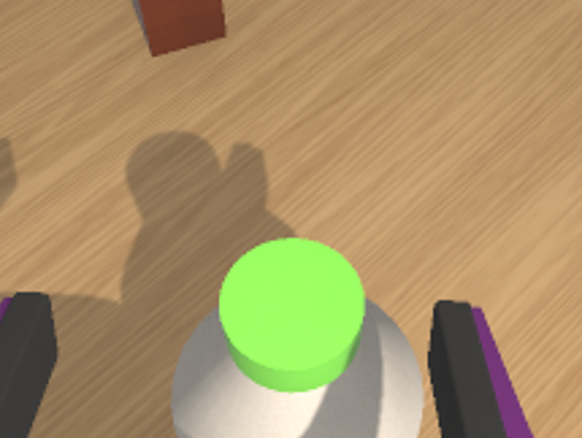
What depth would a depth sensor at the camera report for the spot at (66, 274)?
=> 38.1 cm or so.
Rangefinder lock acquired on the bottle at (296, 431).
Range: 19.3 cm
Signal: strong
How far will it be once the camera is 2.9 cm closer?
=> That comes to 16.4 cm.
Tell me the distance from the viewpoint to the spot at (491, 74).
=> The camera is 43.2 cm from the spot at (491, 74).
